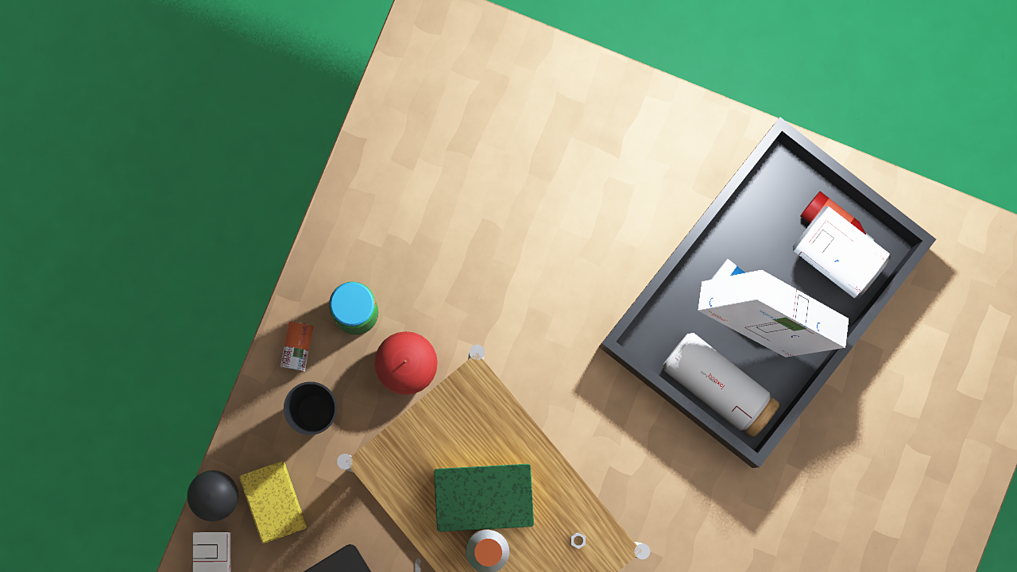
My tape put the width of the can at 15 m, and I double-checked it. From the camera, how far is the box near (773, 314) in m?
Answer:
3.08 m.
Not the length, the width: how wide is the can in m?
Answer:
I think there's been a mix-up: it looks like 0.07 m, not 15 m.
